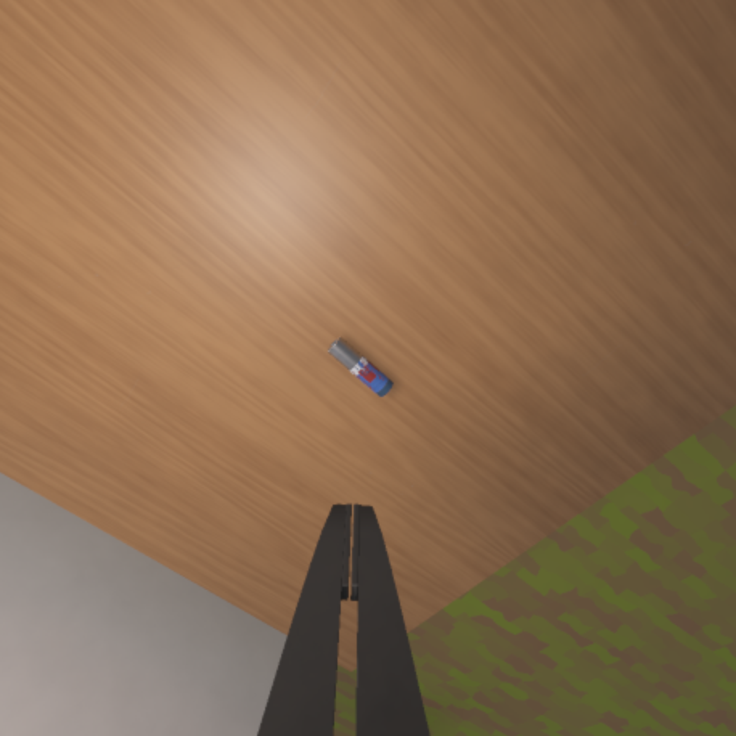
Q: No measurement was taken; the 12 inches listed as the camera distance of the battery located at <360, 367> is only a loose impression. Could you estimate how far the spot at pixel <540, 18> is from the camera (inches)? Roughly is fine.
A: approx. 11 inches
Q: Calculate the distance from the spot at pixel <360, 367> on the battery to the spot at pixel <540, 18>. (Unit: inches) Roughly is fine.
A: approx. 11 inches
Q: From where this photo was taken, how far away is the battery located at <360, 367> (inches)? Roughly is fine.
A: approx. 14 inches
